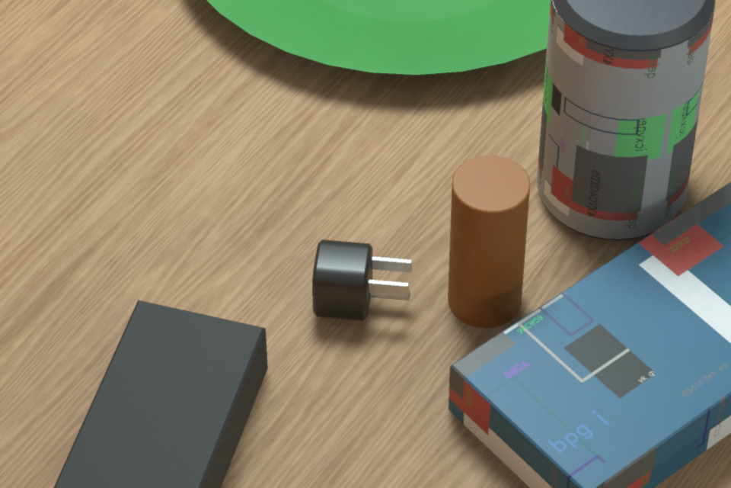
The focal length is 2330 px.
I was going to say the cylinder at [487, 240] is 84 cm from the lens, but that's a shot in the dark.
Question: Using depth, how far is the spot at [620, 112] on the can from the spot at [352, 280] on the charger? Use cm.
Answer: They're about 12.9 centimetres apart.

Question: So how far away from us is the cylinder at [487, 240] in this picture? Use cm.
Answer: Somewhere near 93.5 centimetres.

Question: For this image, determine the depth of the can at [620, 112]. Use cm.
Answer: The camera is 94.5 centimetres from the can at [620, 112].

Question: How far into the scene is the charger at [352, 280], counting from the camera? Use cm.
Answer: It's roughly 95.9 centimetres from the lens.

